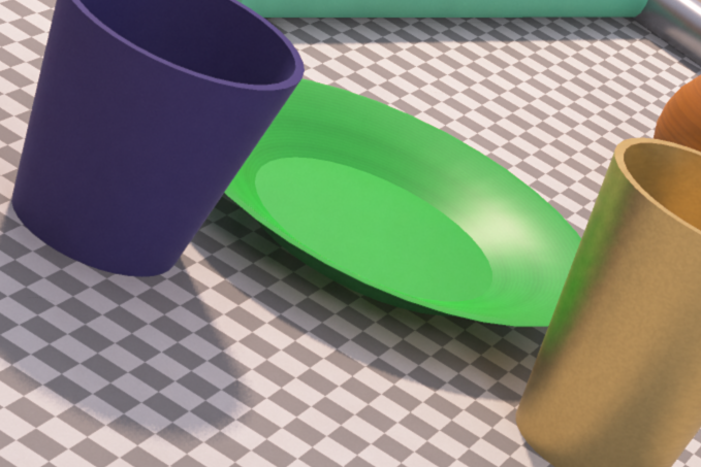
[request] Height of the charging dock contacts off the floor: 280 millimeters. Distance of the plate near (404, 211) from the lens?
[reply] Roughly 944 millimeters
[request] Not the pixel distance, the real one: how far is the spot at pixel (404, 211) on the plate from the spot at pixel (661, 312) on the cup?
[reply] Roughly 173 millimeters
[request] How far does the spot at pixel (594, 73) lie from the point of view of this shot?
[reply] Roughly 1190 millimeters
